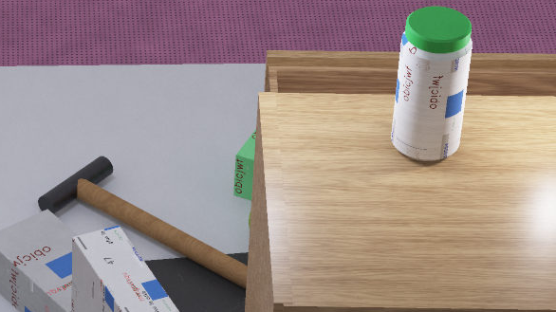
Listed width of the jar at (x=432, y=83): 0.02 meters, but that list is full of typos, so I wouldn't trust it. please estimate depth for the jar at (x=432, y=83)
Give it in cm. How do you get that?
Real size ≈ 6.2 cm
Opposite edges: (398, 80), (465, 87)
Size in pixels = √((465 − 398)² + (87 − 80)²) = 67 px
Focal length ≈ 2390 px
Distance from the camera = focal length × real size / size in pixels = 2390 × 6.2 / 67 = 221.2 cm
